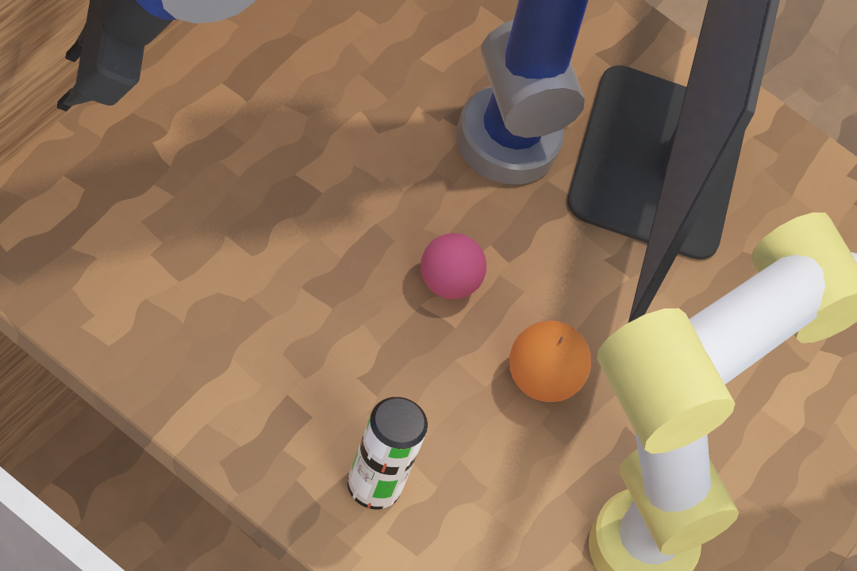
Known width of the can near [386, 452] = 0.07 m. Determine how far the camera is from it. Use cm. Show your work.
Real size ≈ 7.0 cm (given)
Opposite edges: (360, 442), (413, 463)
Size in pixels = √((413 − 360)² + (463 − 442)²) = 57 px
Focal length ≈ 2140 px
Distance = focal length × real size / size in pixels = 2140 × 7.0 / 57 = 262.8 cm
